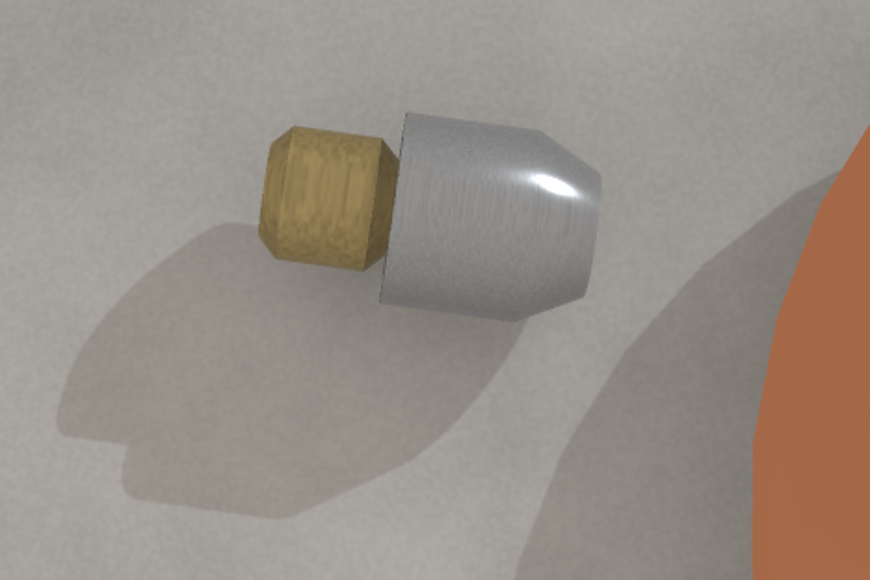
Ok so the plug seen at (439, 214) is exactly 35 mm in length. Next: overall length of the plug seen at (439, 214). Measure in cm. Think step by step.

Actual size = 3.5 cm, as given
So the length is 3.5 cm.
